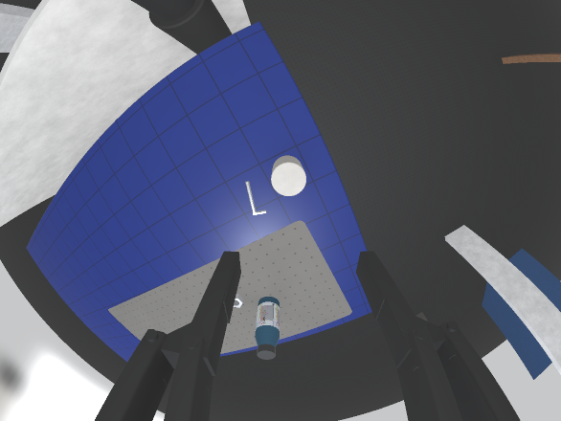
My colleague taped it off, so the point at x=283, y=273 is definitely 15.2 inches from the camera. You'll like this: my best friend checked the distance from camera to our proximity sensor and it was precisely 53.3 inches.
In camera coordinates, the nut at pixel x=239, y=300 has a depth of 15.6 inches.
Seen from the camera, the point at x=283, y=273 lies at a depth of 15.2 inches.
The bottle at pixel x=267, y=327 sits 13.3 inches from the camera.
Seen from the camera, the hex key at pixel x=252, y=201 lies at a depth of 13 inches.
